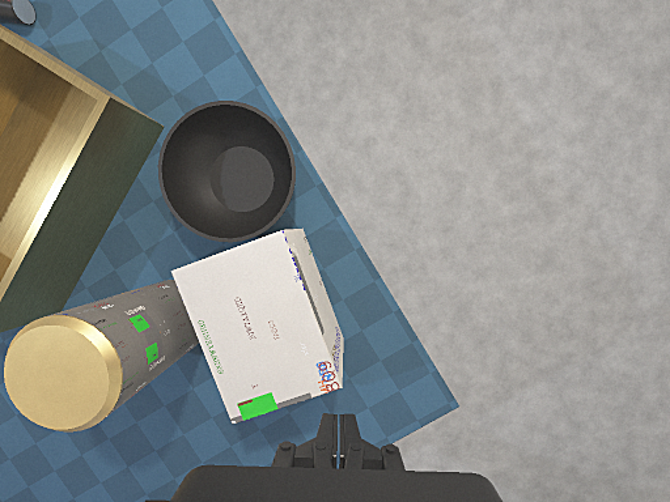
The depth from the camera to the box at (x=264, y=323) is 19.7 centimeters.
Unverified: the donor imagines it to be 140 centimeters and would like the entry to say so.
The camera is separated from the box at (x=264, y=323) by 19.7 centimeters.
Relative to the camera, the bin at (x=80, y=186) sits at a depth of 23.4 centimeters.
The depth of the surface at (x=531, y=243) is 119.6 centimeters.
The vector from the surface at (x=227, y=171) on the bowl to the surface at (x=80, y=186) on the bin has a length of 10.4 centimeters.
